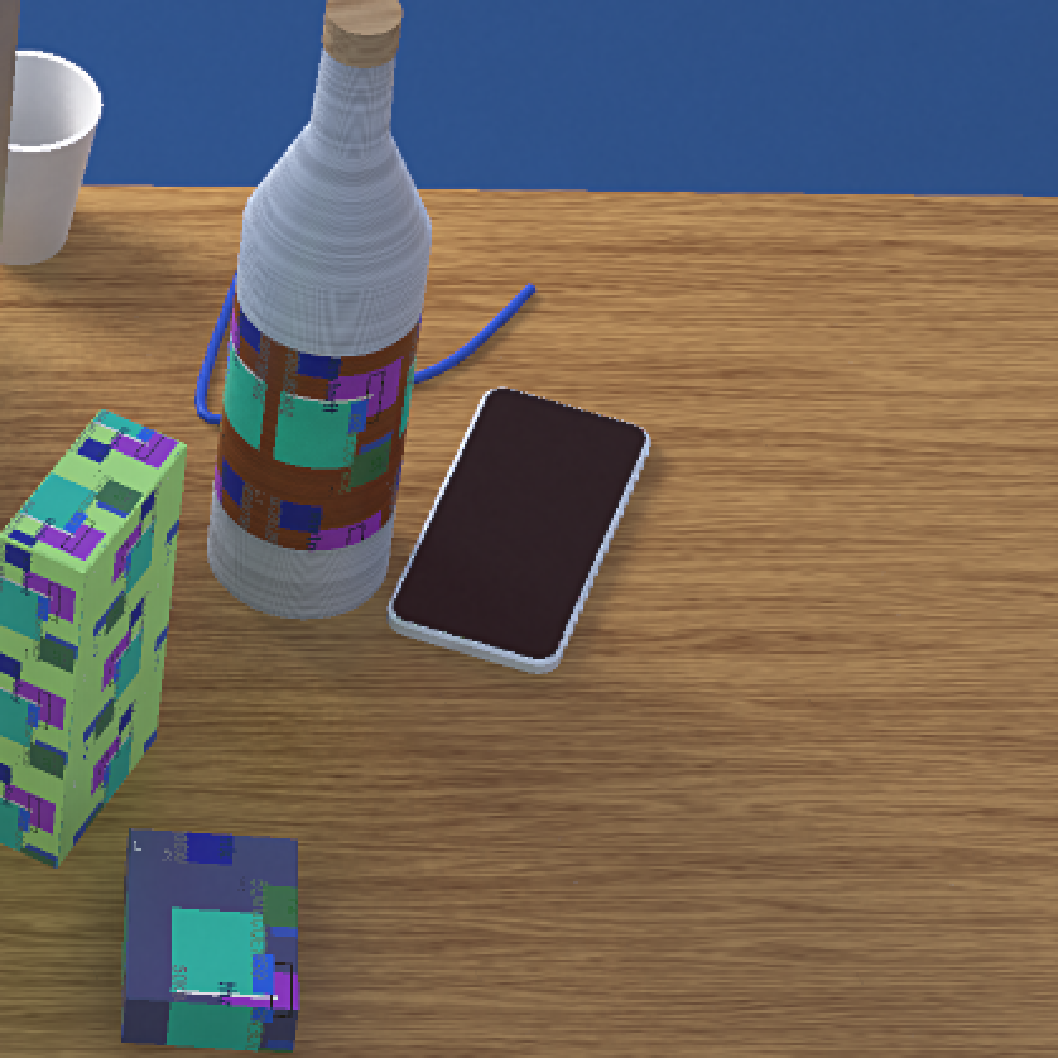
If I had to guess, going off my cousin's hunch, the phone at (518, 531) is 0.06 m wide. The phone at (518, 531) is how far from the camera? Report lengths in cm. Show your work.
Physical span ~ 7.5 cm
Opposite edges: (437, 495), (600, 564)
Span in the image = sqrt((600 - 437)**2 + (564 - 495)**2) = 177 px
Focal length ~ 7560 px
Depth = focal length * physical span / span in the image = 7560 * 7.5 / 177 = 320.3 cm
